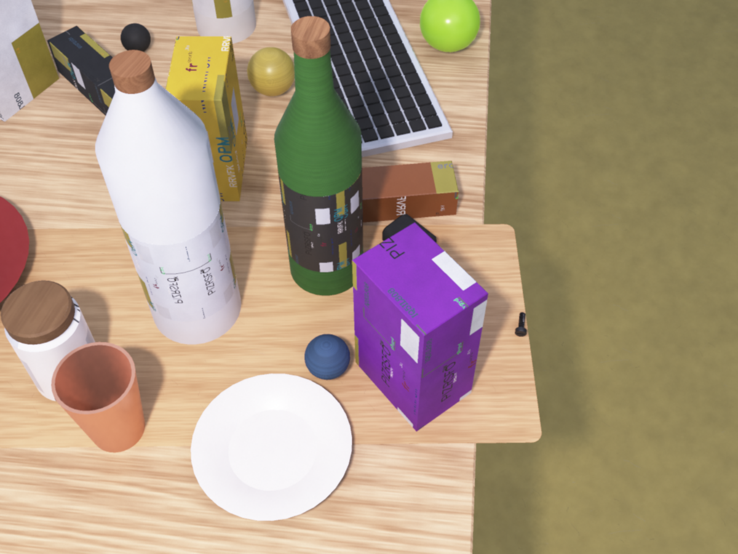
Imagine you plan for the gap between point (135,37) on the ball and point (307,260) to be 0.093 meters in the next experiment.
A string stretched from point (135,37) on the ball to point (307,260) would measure 0.427 meters.
